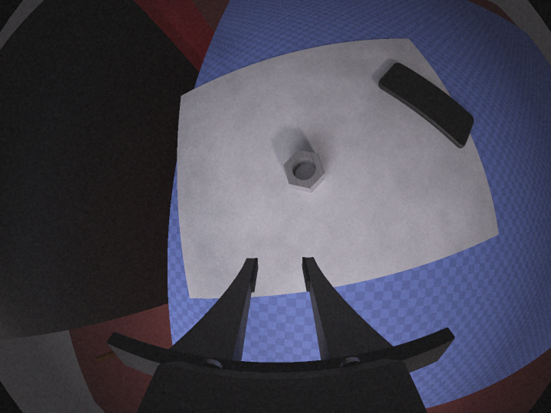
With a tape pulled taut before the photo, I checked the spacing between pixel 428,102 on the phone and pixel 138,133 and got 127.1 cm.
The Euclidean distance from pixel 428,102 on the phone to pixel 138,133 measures 127.1 cm.
